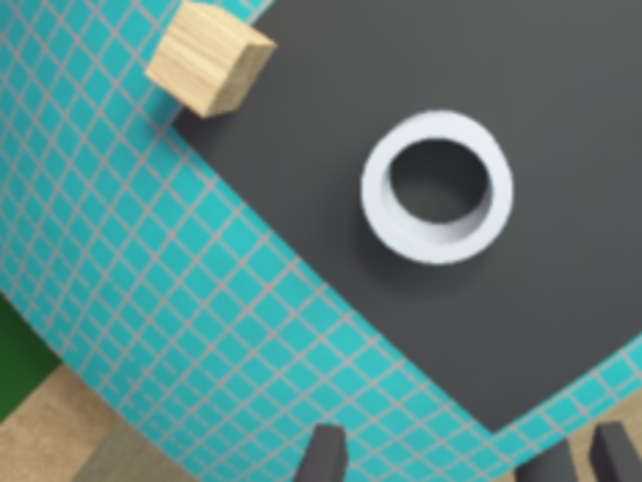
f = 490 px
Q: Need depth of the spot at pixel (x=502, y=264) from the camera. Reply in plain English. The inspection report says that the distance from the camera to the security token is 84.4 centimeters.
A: The z-distance from the camera to the spot at pixel (x=502, y=264) is 36.9 centimeters.
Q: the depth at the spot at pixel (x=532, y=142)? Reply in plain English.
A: Measured from the camera, the spot at pixel (x=532, y=142) is 33.1 centimeters away.
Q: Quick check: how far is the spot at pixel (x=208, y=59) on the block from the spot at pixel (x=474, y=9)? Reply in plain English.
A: The Euclidean distance from the spot at pixel (x=208, y=59) on the block to the spot at pixel (x=474, y=9) measures 18.8 centimeters.
